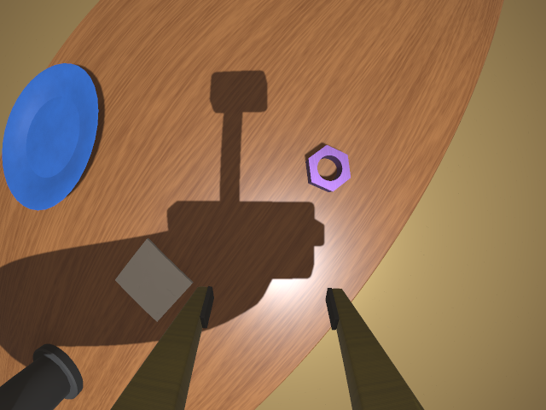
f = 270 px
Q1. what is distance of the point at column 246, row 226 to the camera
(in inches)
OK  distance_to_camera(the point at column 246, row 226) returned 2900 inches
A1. 2900 inches can't be right. It looks like about 10.6 inches.

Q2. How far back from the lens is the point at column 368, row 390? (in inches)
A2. About 3.2 inches.

